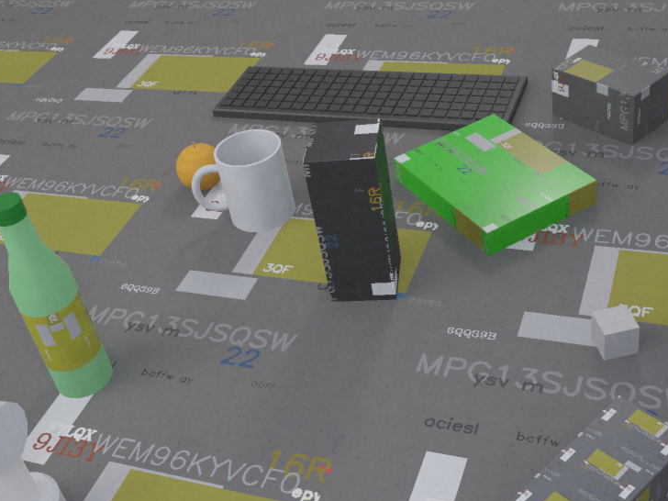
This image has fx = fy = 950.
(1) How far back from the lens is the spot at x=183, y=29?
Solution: approx. 166.1 cm
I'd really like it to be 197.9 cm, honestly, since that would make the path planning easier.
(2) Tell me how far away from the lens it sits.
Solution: approx. 166.1 cm
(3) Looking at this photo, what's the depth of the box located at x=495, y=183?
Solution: approx. 110.8 cm
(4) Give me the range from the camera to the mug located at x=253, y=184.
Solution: approx. 111.8 cm
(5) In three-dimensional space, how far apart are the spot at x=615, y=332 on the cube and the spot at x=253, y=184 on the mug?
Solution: approx. 44.9 cm
